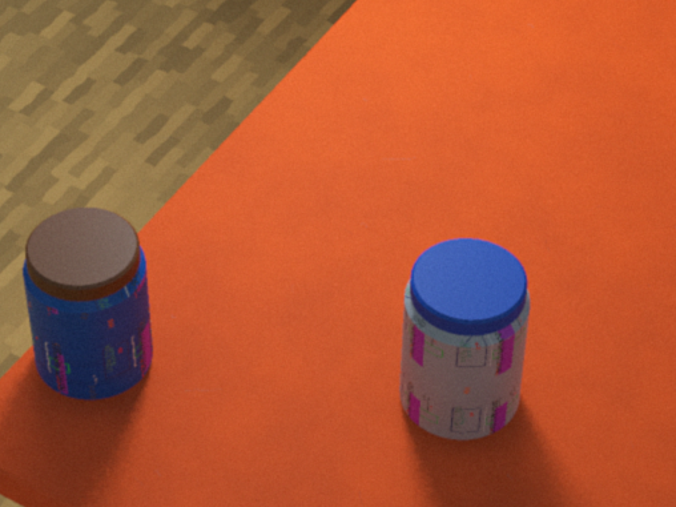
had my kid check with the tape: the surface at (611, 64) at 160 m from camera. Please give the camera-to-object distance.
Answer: About 160 centimetres, going by the photo. Is 160 m a typo?
